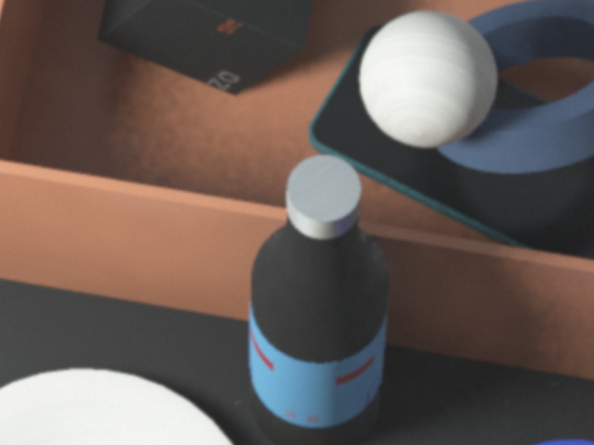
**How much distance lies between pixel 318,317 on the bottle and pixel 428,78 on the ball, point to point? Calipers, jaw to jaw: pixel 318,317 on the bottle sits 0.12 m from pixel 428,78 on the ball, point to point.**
0.12 m.

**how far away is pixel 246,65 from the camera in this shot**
1.49 m.

